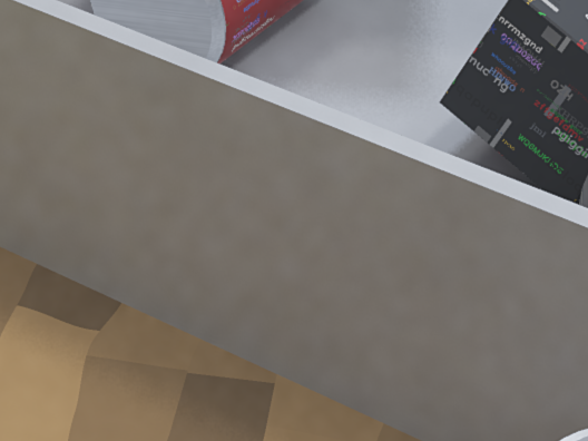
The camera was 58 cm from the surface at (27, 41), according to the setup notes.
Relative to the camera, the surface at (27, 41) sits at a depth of 58 cm.
